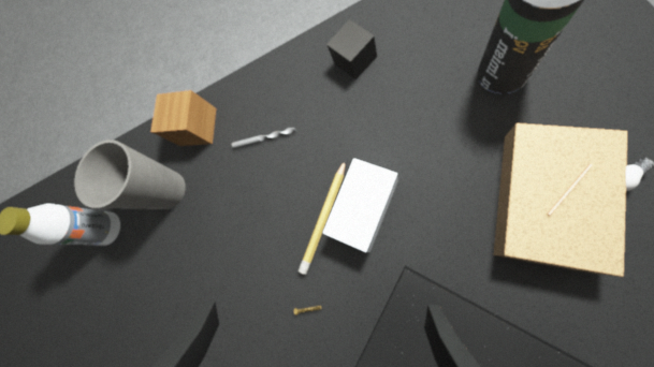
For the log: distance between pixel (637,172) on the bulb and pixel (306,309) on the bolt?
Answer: A straight line from pixel (637,172) on the bulb to pixel (306,309) on the bolt would be 34.7 cm long.
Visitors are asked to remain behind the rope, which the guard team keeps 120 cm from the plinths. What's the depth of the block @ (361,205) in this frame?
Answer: The distance between the lens and the block @ (361,205) is 31.7 cm.
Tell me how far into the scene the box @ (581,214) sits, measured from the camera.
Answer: The box @ (581,214) is at a depth of 26.4 cm.
